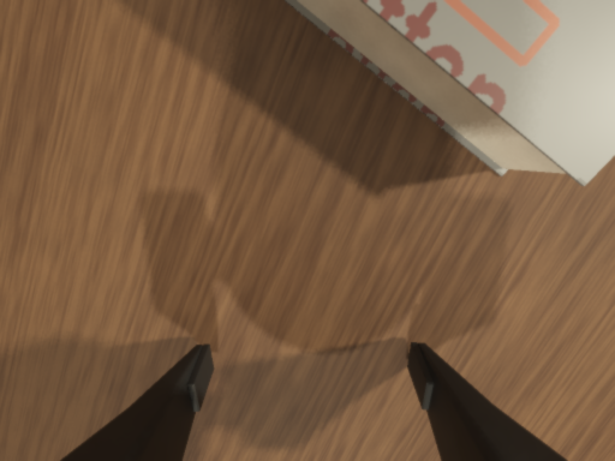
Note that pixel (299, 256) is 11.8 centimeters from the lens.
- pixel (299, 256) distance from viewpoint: 11.8 centimeters
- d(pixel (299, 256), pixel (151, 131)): 6.7 centimeters
